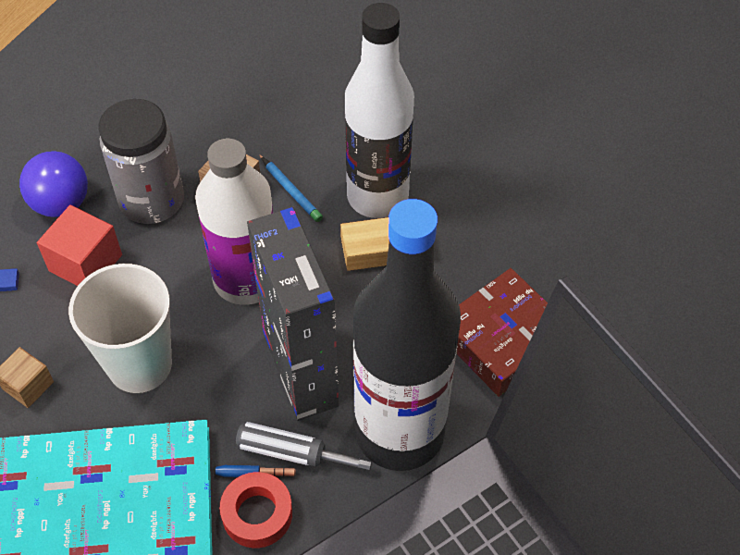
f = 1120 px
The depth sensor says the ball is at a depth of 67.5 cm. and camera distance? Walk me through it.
Distance ≈ 67.5 cm (from the question)
So the depth is 67.5 cm.
